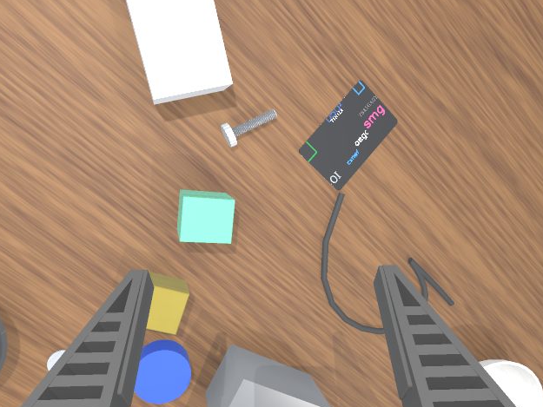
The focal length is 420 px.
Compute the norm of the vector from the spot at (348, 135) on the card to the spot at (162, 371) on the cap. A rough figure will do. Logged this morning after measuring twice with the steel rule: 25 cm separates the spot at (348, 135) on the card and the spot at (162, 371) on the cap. 25 cm
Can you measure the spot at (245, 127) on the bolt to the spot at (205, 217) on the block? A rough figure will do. 8 cm
